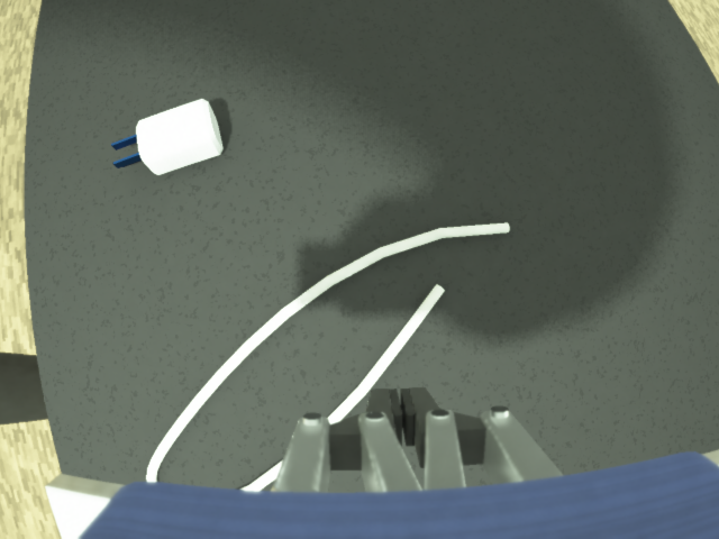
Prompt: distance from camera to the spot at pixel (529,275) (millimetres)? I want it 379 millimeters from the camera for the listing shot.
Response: 253 millimeters

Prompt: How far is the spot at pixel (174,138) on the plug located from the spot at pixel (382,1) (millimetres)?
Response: 177 millimeters

